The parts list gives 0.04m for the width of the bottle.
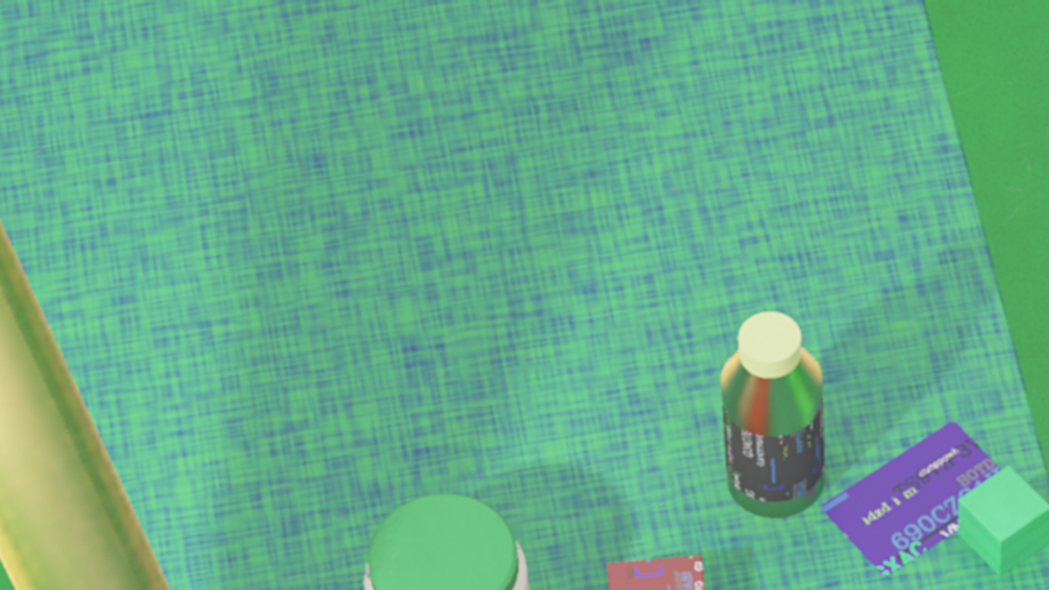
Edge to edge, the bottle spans 0.04m.
